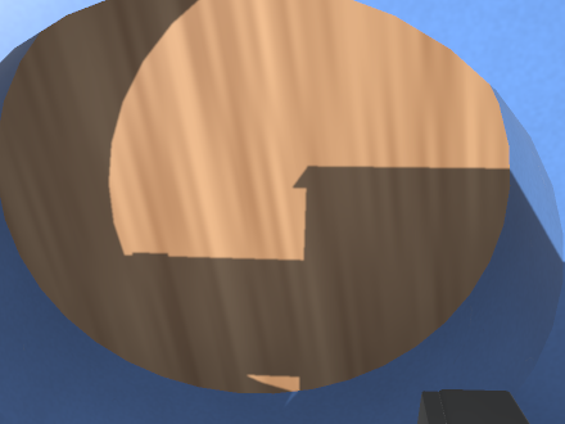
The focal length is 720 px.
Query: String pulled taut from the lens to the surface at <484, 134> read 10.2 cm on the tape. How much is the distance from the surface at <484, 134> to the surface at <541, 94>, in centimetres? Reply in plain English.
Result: Measured point to point, the surface at <484, 134> and the surface at <541, 94> are 2.8 cm apart.
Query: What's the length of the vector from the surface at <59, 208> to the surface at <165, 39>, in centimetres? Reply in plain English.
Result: In the real scene, the surface at <59, 208> and the surface at <165, 39> are separated by 3.2 cm, point to point.
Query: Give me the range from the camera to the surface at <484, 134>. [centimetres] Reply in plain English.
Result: Measured from the camera, the surface at <484, 134> is 10.2 cm away.
